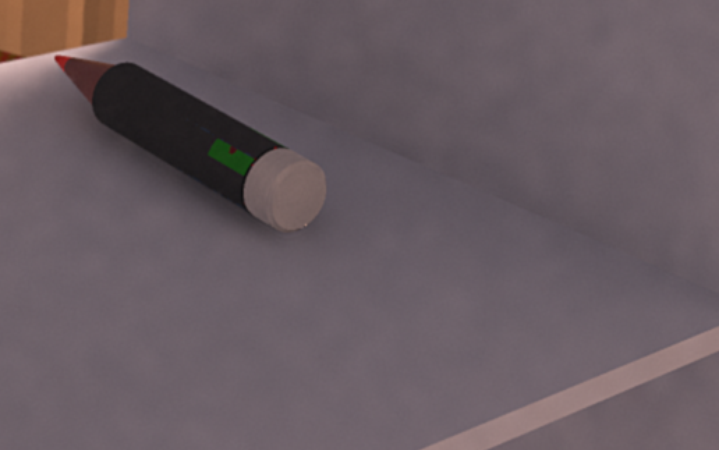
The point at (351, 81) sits 509 mm from the camera.
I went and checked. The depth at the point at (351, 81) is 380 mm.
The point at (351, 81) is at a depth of 380 mm.
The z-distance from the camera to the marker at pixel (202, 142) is 345 mm.
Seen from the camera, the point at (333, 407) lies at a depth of 285 mm.
